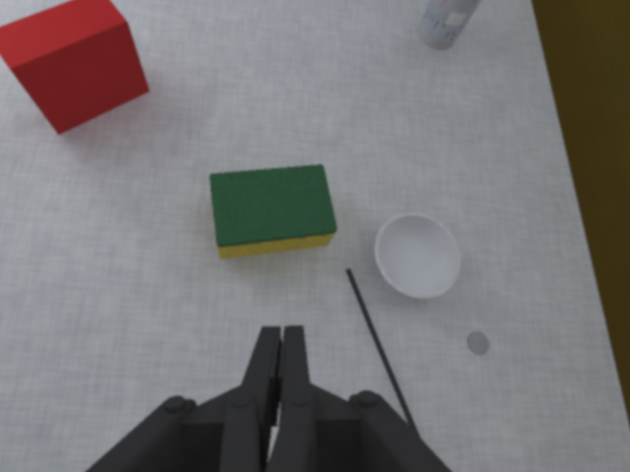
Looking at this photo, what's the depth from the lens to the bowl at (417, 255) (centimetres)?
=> Approximately 39.5 cm
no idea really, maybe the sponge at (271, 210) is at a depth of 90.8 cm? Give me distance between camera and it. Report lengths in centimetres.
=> Approximately 34.7 cm
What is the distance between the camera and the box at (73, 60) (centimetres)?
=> Approximately 32.8 cm
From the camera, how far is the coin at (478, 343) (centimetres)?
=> Approximately 37.7 cm
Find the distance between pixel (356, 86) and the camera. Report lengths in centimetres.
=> Approximately 45.7 cm
